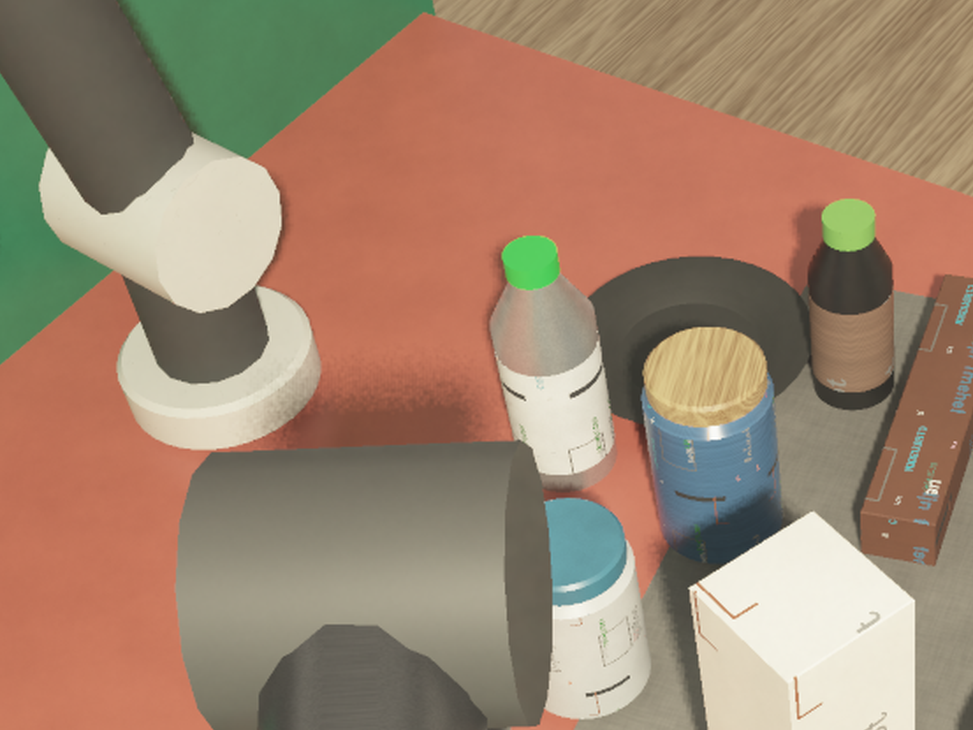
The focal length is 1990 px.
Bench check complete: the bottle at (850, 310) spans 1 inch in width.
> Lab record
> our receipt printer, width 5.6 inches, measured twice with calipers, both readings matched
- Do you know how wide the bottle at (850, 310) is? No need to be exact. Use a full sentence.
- The physical width of the bottle at (850, 310) comes out to 1 inch.
